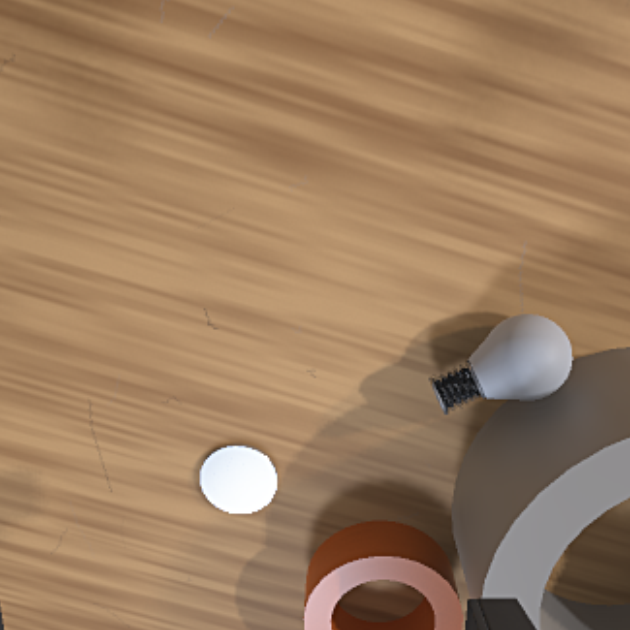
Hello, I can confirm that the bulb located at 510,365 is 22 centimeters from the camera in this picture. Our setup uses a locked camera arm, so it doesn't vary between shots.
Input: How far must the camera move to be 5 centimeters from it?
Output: 17 centimeters
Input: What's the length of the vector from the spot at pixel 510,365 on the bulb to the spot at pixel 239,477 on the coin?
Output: approx. 10.4 centimeters
